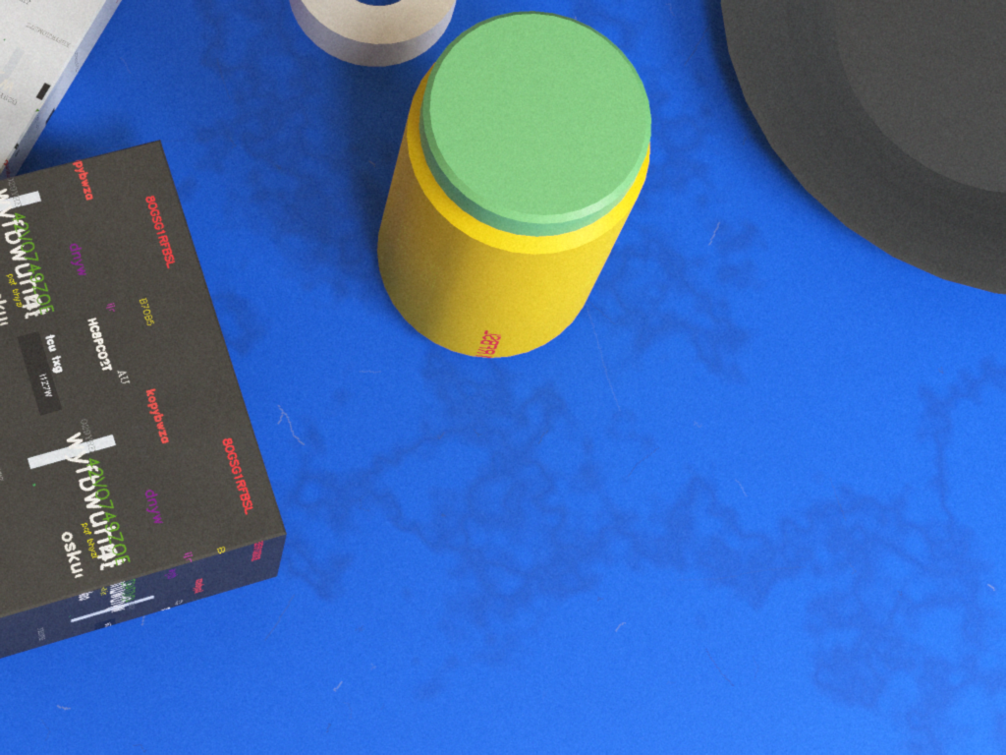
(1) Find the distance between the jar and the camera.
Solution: I'd say 78.4cm.
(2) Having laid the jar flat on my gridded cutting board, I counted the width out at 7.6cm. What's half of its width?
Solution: It works out to 3.8cm.
